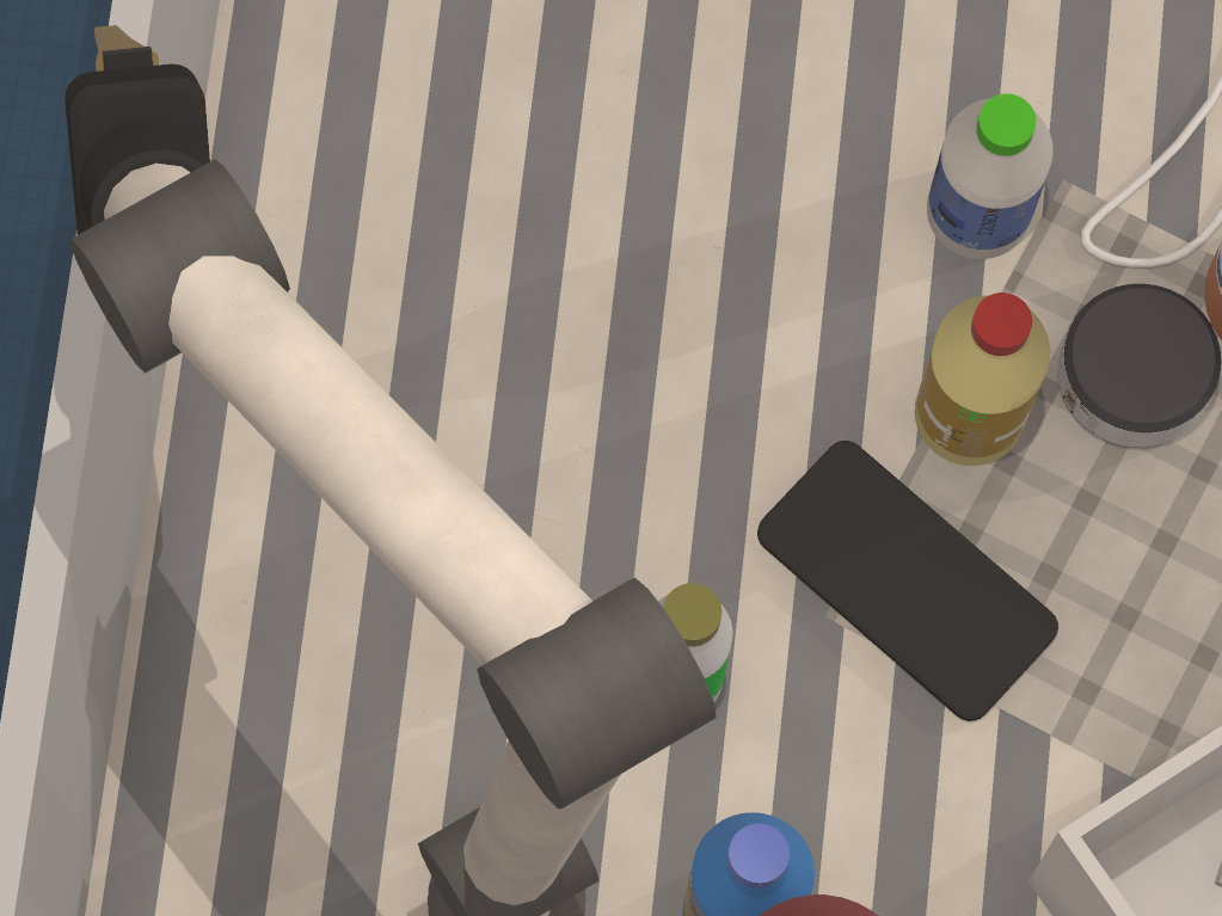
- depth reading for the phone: 2.29 metres
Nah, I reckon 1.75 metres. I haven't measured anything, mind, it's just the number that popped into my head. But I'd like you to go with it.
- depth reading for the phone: 2.29 metres
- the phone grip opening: 0.08 metres
